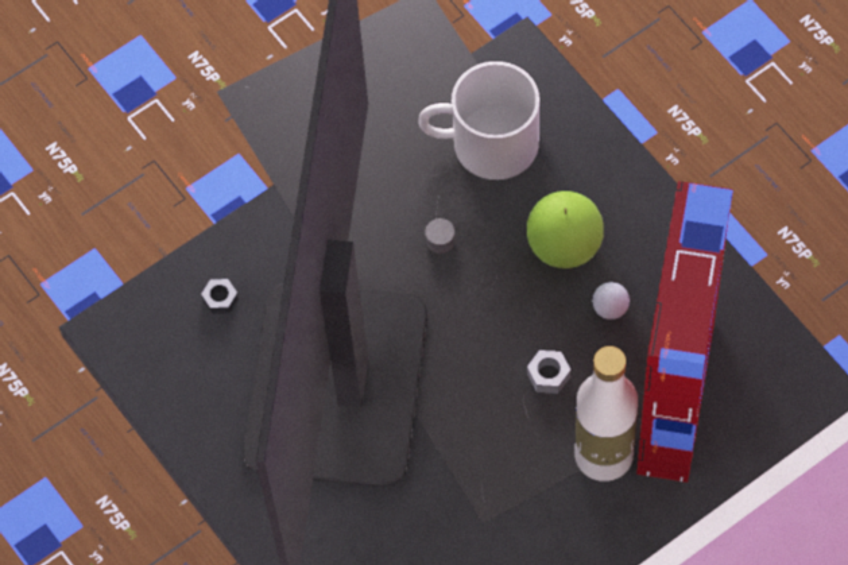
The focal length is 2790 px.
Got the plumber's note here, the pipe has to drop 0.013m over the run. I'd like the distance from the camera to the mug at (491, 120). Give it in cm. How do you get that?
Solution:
Actual size ≈ 11.4 cm
Opposite edges: (457, 84), (532, 159)
Size in the image = √((532 - 457)² + (159 - 84)²) = 106 px
Depth = focal length × actual size / size in the image = 2790 × 11.4 / 106 = 300.1 cm
